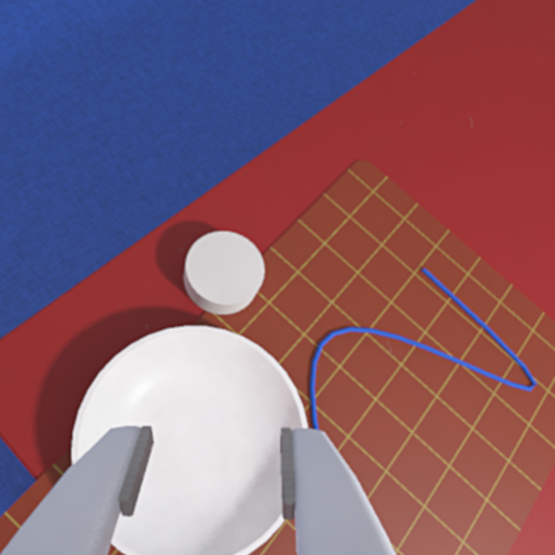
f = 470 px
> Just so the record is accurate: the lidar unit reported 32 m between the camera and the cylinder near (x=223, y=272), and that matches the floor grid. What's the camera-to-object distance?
About 31.6 centimeters, going by the photo. Is 32 m a typo?
